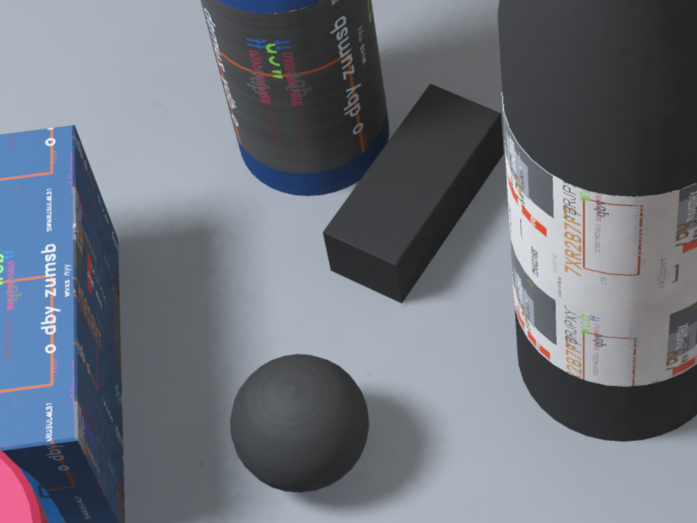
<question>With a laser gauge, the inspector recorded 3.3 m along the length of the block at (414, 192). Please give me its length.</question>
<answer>That 3.3 m doesn't fit this picture. I'd estimate 3.3 inches.</answer>
